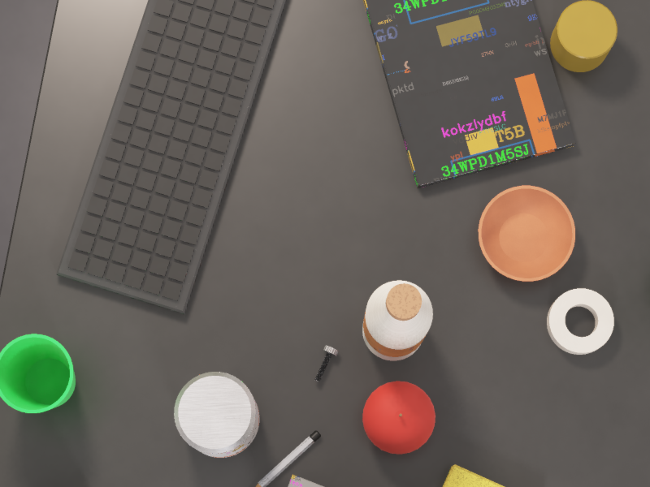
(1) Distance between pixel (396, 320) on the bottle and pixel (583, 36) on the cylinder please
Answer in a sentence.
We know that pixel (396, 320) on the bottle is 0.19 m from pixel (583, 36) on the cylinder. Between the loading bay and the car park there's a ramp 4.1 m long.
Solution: That's given as 0.19 m.
